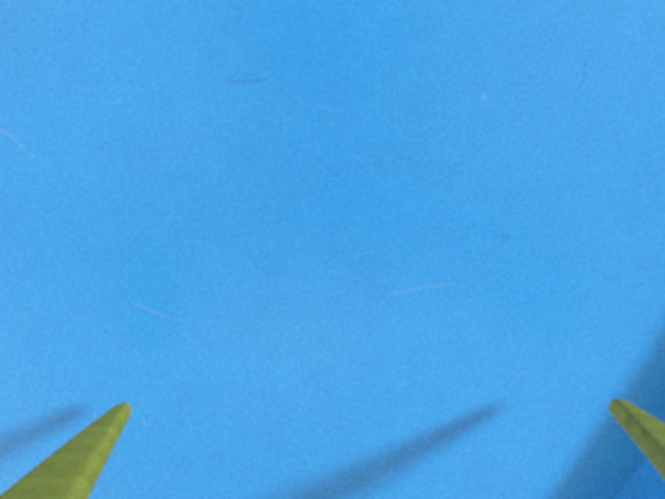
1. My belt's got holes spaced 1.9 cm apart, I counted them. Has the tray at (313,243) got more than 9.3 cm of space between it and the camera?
No
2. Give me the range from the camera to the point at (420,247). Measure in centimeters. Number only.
8.2
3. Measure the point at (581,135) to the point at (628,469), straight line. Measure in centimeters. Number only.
9.8
